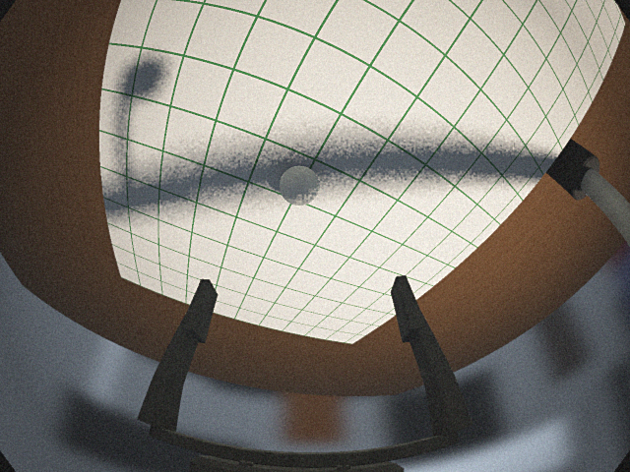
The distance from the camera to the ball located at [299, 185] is 21.2 cm.
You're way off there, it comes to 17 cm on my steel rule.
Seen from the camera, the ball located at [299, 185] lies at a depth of 17 cm.
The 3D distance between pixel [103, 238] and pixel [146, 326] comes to 115.7 cm.
